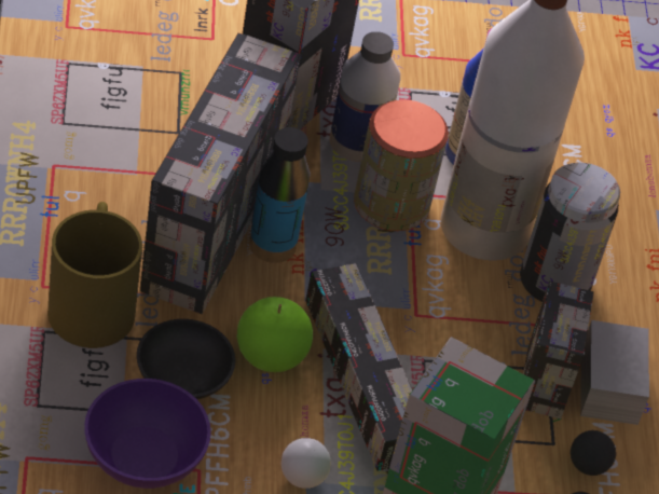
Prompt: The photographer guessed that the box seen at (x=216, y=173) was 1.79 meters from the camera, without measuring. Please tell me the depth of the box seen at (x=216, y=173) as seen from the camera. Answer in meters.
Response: It's roughly 1.95 meters from the lens.

